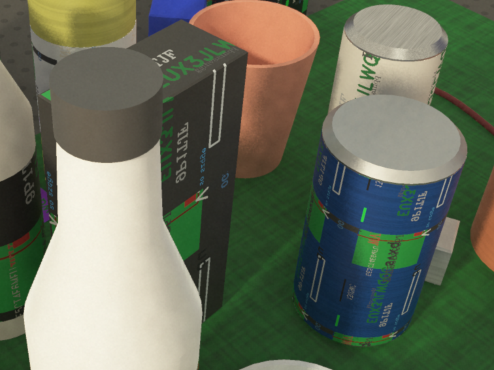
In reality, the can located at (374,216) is 0.063 meters wide.
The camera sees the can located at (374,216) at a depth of 0.375 meters.
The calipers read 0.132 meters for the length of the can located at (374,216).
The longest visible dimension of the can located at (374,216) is 0.132 meters.
